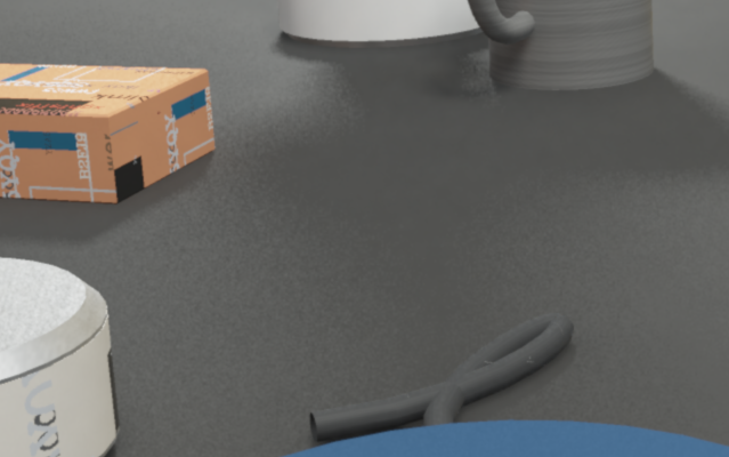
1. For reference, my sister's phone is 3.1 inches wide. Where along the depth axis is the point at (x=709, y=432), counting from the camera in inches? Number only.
15.4
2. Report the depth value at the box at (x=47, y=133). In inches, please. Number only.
23.6
